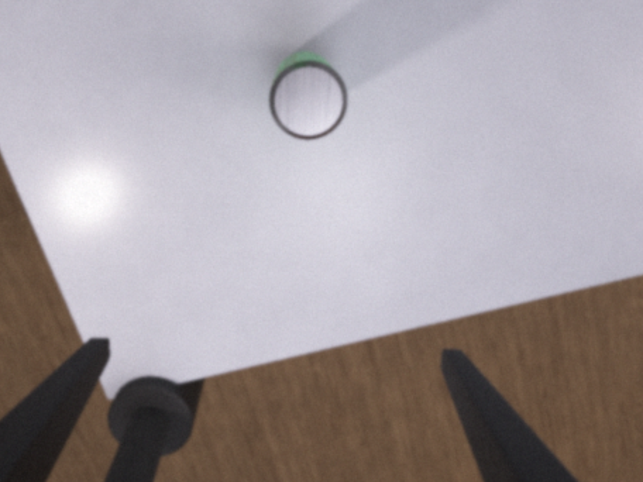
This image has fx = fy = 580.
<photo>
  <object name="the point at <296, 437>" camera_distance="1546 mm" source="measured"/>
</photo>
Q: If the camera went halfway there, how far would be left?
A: 773 mm
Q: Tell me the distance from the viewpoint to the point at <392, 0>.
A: about 488 mm
